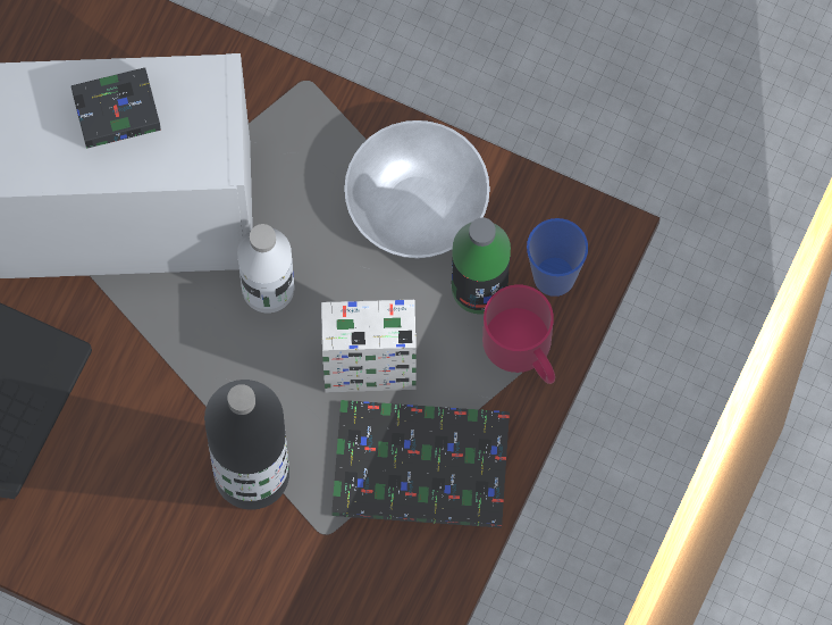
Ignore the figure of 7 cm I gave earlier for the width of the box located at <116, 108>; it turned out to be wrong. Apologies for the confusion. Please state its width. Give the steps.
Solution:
Distance from the camera ≈ 462.5 cm
Endpoints: (78, 117), (152, 98)
Span in pixels = √((152 - 78)² + (117 - 98)²) = 76 px
Focal length ≈ 4140 px
Real span = distance from the camera × span in pixels / focal length = 462.5 × 76 / 4140 = 8.5 cm
